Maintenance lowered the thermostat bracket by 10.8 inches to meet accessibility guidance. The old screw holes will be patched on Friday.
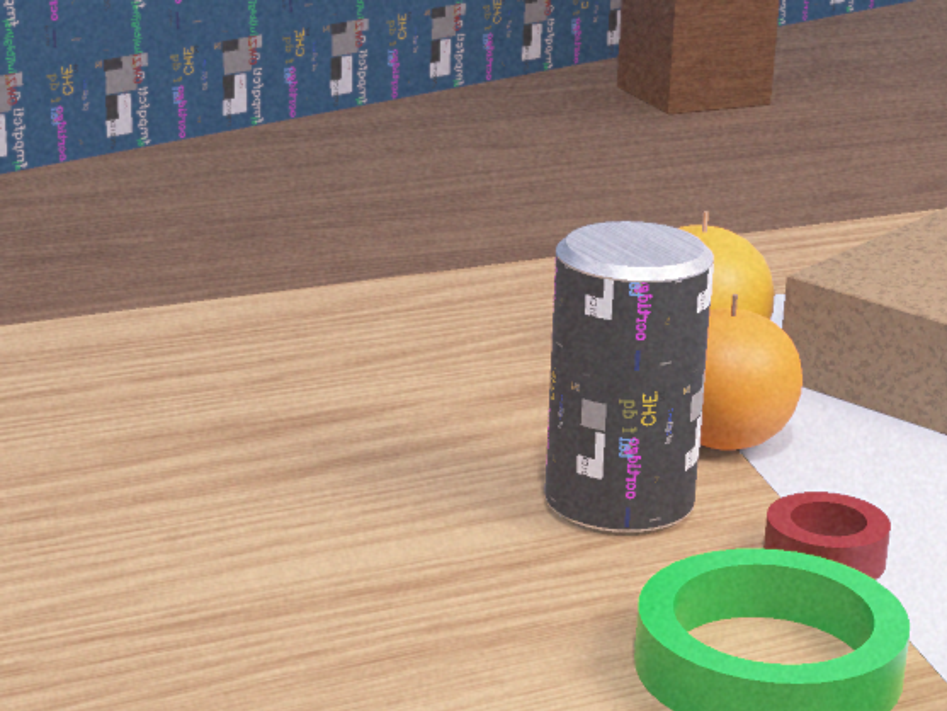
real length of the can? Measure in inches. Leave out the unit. 5.3
